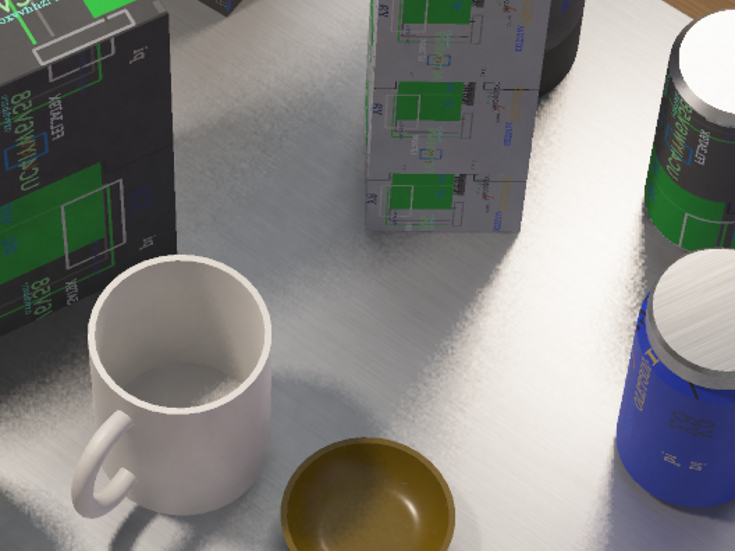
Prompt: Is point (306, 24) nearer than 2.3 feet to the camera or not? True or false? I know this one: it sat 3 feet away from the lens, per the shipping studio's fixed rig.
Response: false

